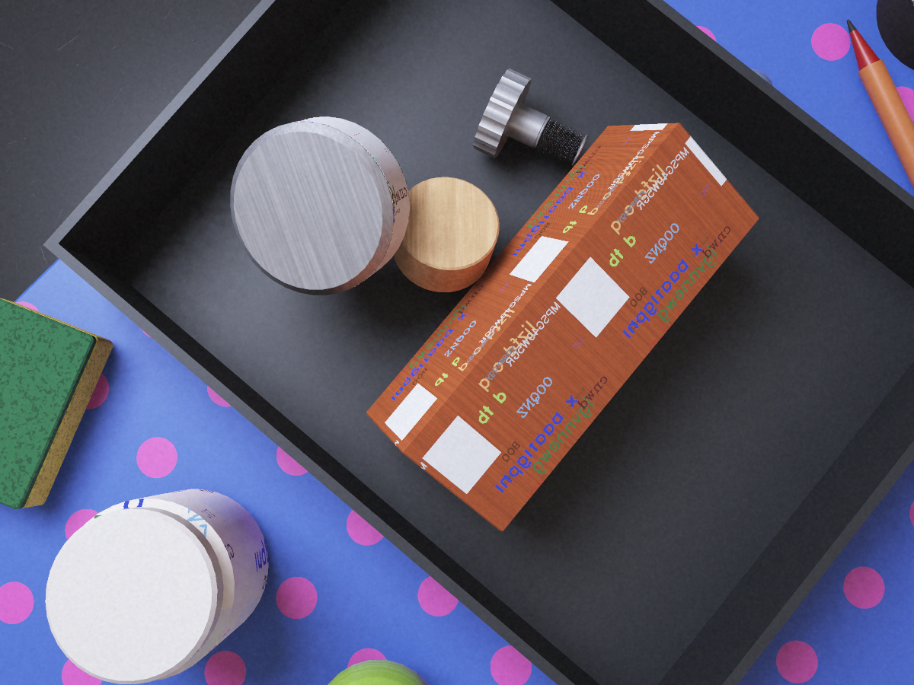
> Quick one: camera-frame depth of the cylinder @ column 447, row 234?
~47.5 centimetres
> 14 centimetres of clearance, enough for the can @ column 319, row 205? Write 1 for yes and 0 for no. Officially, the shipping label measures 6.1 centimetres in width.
1
